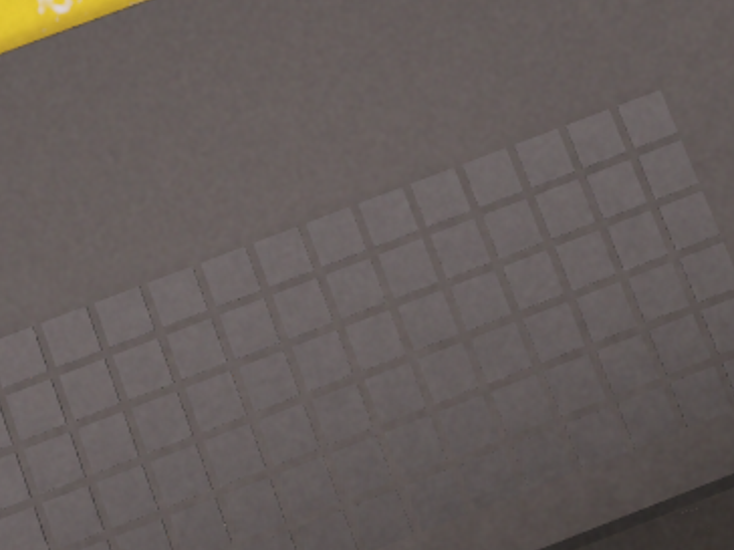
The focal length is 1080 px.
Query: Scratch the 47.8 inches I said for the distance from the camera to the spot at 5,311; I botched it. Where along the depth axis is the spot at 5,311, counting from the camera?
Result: 14.9 inches.
